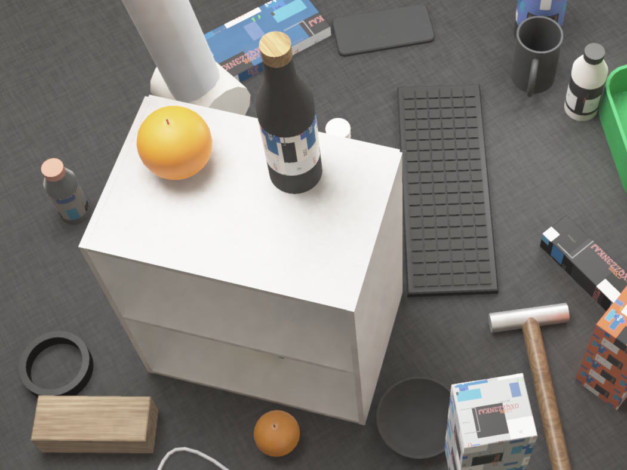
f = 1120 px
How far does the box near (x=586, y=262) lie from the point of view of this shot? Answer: 159 centimetres
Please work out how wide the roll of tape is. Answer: 10 centimetres
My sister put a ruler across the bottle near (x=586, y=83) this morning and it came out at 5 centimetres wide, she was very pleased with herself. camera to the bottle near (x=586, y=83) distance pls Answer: 162 centimetres
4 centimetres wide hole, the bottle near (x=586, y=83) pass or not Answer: nope
